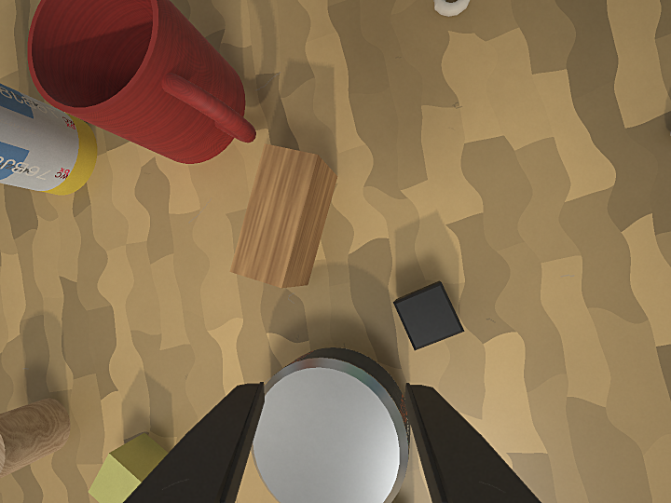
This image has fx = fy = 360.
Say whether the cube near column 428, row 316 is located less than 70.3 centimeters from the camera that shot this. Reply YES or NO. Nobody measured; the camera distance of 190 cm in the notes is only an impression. YES
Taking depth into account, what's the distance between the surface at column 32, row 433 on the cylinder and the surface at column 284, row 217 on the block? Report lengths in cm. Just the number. 22.9
